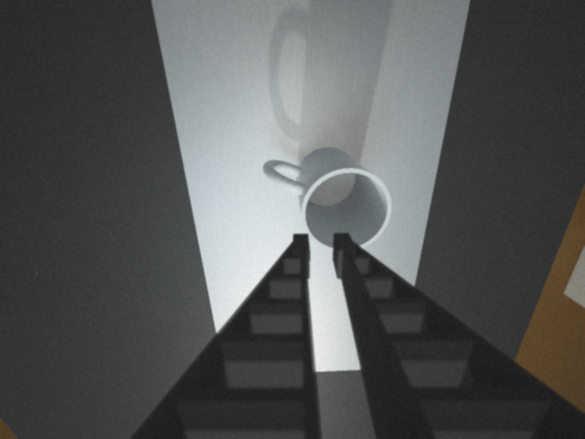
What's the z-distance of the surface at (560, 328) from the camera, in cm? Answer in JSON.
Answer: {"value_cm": 162.5}
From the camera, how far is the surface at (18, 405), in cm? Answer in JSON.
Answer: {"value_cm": 44}
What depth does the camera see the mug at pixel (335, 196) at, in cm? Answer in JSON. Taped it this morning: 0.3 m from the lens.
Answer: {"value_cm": 30}
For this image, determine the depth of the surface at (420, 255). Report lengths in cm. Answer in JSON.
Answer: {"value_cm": 34.1}
